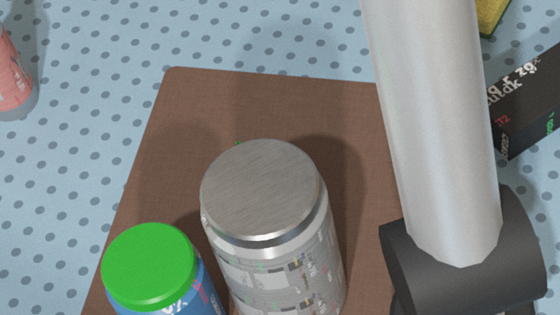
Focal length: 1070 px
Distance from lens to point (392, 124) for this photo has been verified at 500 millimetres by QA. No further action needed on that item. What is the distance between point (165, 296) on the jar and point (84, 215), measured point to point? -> 178 millimetres
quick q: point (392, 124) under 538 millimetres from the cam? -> yep
